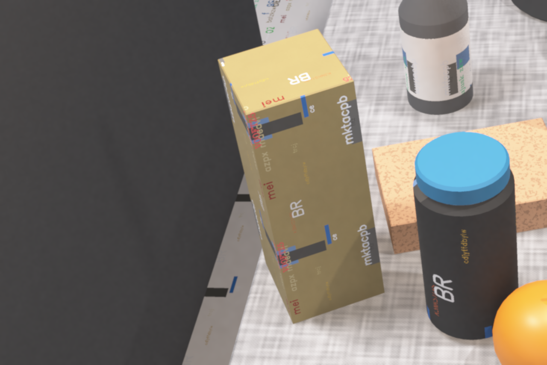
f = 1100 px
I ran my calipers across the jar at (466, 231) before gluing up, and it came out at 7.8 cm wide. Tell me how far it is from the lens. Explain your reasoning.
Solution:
True size ≈ 7.8 cm (given)
Opposite edges: (418, 237), (516, 233)
Size in pixels = √((516 − 418)² + (237 − 233)²) = 98 px
Depth = focal length × true size ÷ size in pixels = 1100 × 7.8 ÷ 98 = 87.6 cm
